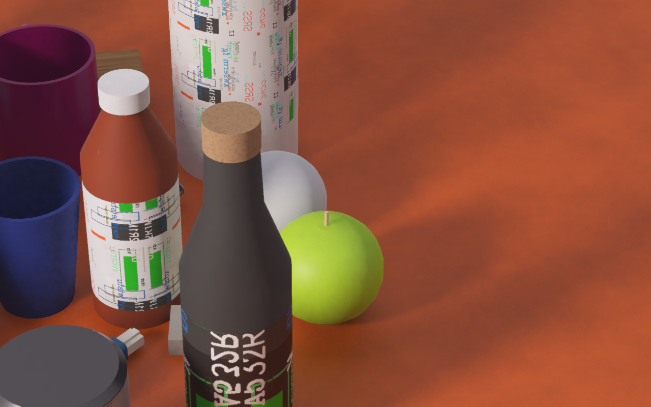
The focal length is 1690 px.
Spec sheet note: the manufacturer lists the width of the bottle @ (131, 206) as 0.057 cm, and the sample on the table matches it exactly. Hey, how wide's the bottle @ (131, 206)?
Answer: That 0.057 cm doesn't fit this picture. I'd estimate 0.057 m.
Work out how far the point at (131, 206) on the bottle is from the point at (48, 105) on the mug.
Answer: around 0.175 m
